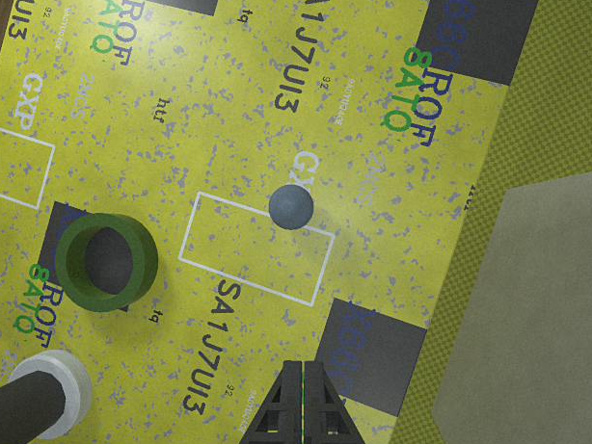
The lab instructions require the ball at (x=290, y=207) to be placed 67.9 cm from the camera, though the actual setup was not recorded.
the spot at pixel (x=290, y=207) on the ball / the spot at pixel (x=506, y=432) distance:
75.7 cm
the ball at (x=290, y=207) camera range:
28.4 cm
